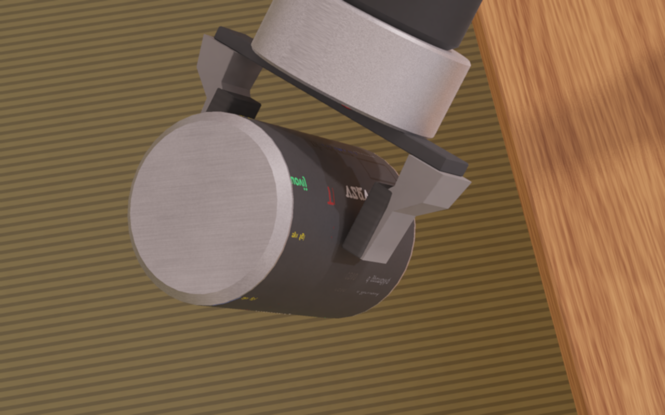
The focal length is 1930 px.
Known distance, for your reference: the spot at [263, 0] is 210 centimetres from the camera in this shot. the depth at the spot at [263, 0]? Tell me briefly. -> According to the information above, 210 centimetres.
